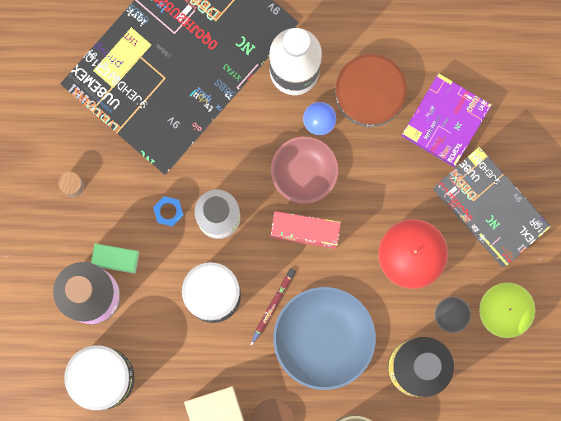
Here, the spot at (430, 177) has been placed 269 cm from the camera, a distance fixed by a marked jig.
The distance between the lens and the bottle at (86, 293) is 249 cm.
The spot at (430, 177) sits 269 cm from the camera.
